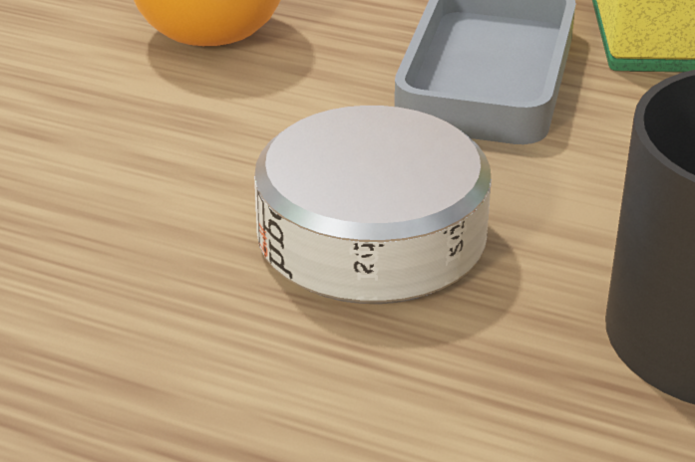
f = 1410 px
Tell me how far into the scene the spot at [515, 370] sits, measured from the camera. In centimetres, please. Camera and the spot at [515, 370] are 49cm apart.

49cm

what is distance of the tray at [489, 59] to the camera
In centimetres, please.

approx. 66.2cm

